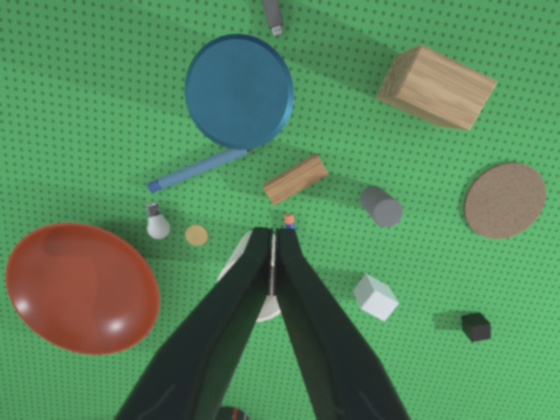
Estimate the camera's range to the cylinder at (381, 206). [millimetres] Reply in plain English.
It's roughly 295mm from the lens.
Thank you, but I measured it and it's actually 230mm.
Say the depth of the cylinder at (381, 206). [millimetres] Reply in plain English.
Based on your figure, 230mm.
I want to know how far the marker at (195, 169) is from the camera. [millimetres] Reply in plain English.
The depth is 254mm.
